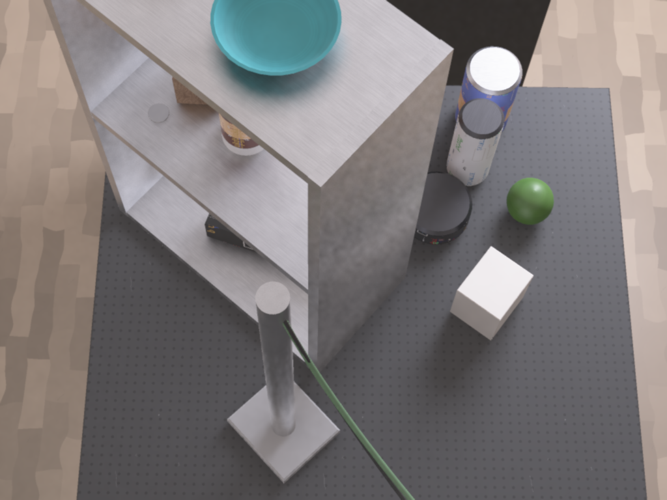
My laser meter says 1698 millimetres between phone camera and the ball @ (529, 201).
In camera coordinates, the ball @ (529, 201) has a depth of 1698 millimetres.
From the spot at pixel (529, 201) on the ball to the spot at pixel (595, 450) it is 361 millimetres.
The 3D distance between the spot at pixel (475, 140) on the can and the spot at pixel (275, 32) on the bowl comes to 561 millimetres.
